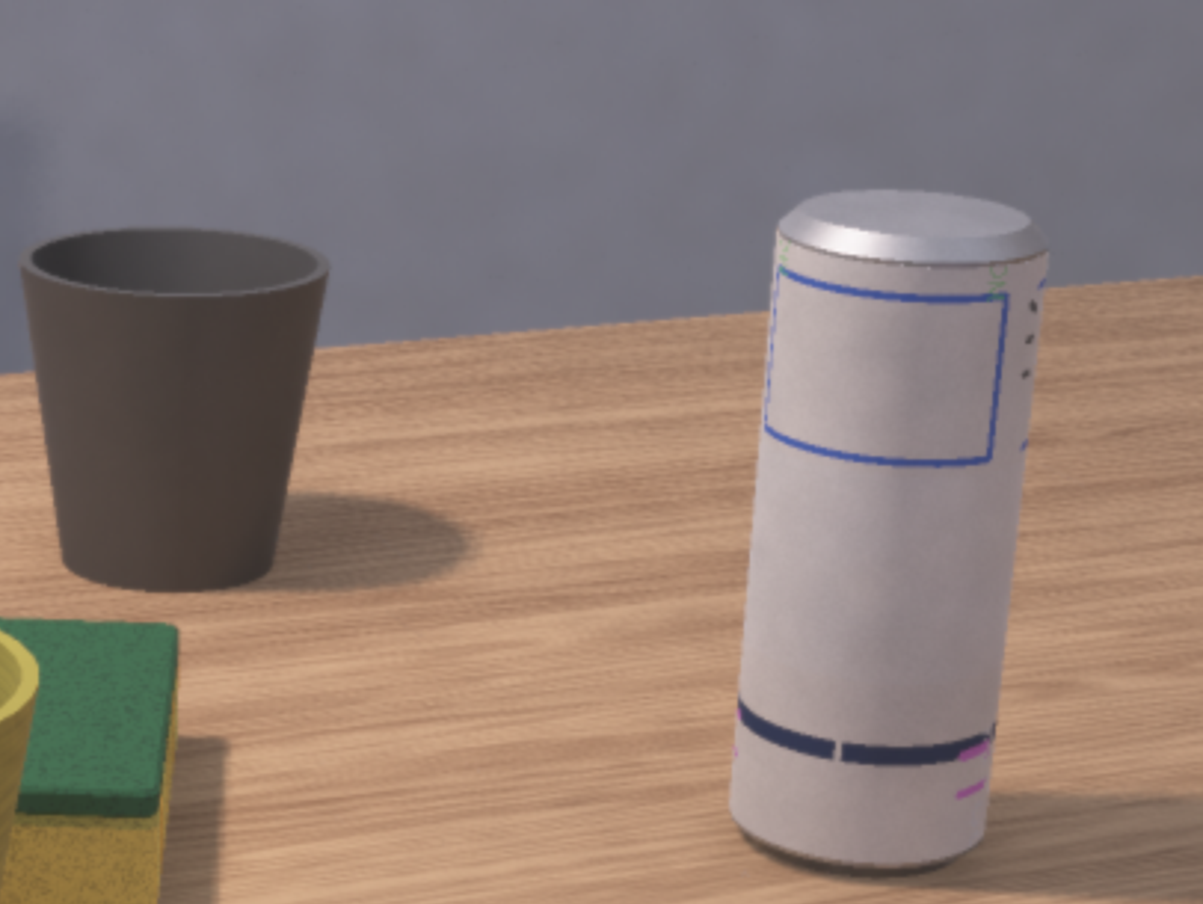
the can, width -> 0.051 metres.
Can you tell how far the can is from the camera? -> 0.674 metres.
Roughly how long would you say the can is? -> 0.138 metres.
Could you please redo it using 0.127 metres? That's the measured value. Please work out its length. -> 0.127 metres.
